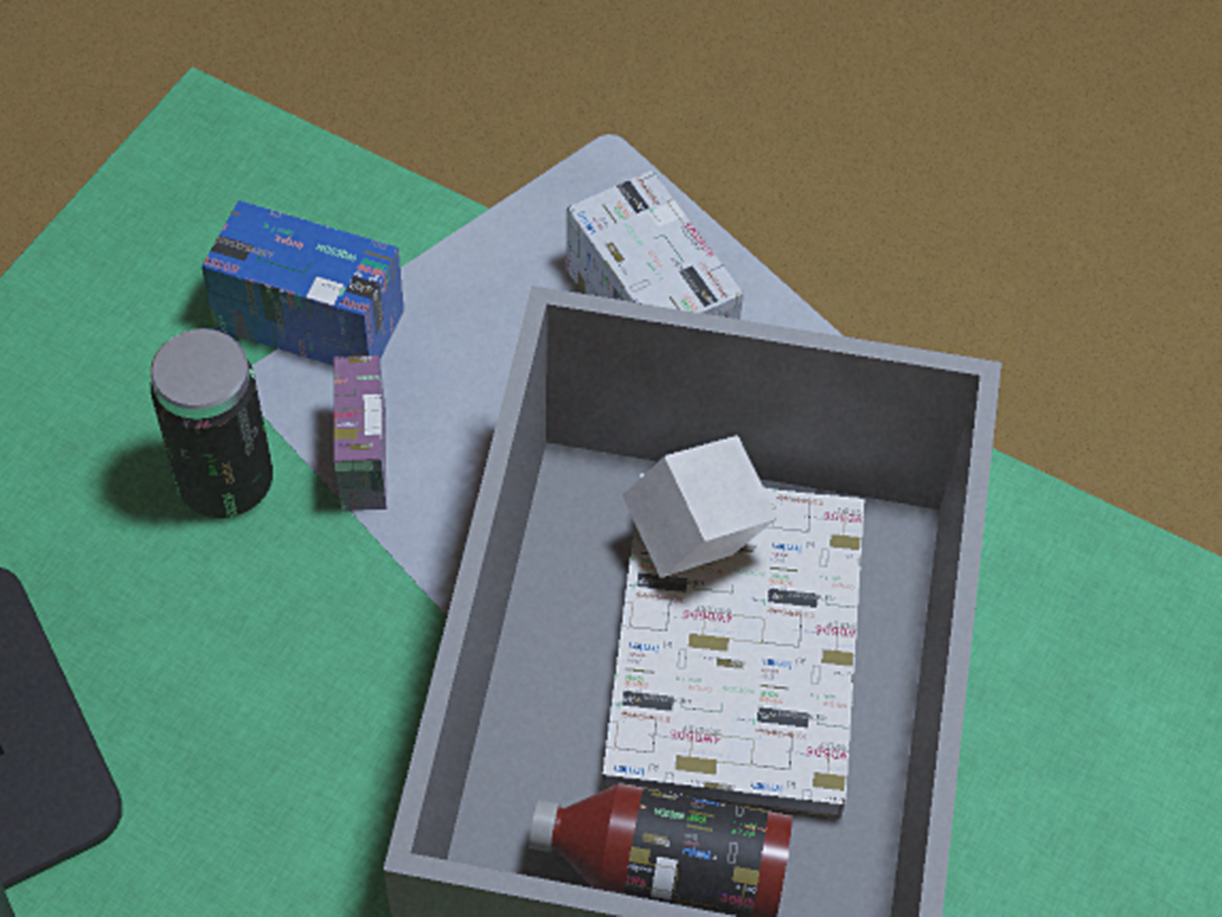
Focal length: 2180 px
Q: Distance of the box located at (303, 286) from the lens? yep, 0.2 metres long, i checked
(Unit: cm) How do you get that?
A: Real size ~ 20.0 cm, as given
Opposite edges: (206, 258), (400, 316)
Size in pixels = sqrt((400 - 206)**2 + (316 - 258)**2) = 202 px
Distance = focal length * real size / size in pixels = 2180 * 20.0 / 202 = 215.8 cm
